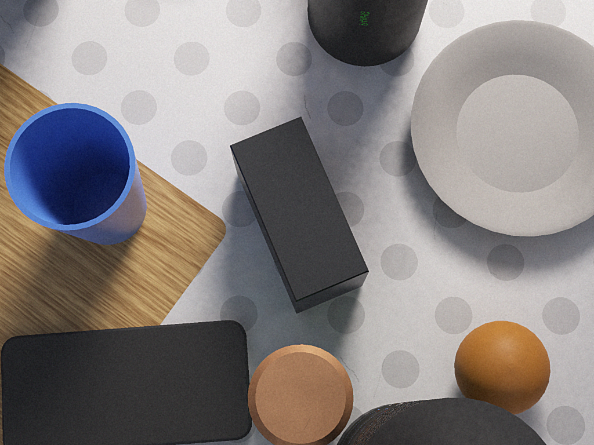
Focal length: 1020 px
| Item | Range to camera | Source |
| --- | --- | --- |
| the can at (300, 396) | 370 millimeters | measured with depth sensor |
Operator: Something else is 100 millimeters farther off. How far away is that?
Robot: 470 millimeters.
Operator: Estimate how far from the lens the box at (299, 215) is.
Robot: 429 millimeters.
